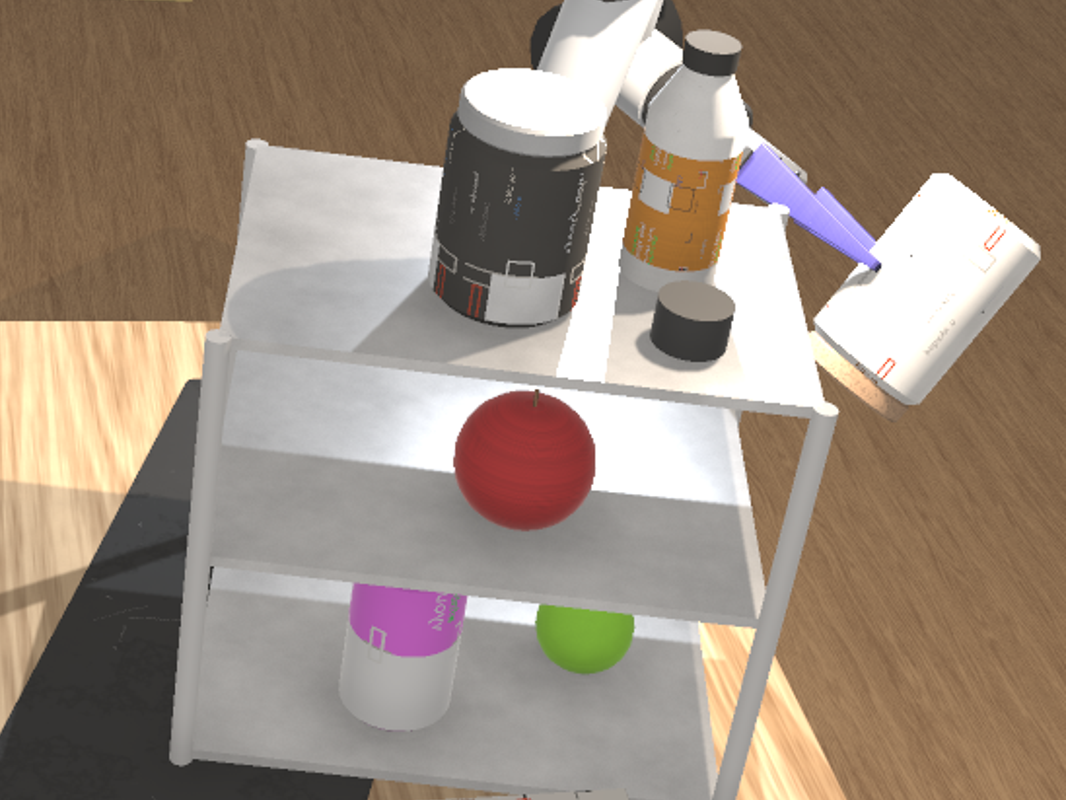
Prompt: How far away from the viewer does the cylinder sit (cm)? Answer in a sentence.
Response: The camera is 115.3 centimetres from the cylinder.

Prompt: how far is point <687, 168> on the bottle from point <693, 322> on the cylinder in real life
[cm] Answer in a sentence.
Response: I get 8.8 centimetres.

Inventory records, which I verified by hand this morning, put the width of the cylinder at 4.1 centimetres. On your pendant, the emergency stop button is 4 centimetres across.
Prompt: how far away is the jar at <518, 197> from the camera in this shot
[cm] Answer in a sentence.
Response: The depth is 113.6 centimetres.

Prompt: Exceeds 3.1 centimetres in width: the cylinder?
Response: Yep.

